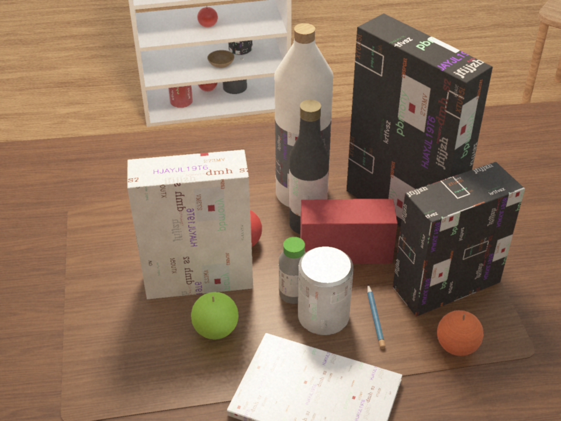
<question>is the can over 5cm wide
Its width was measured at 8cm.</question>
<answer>Yes</answer>
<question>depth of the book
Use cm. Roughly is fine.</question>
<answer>The camera sees the book at a depth of 121cm.</answer>
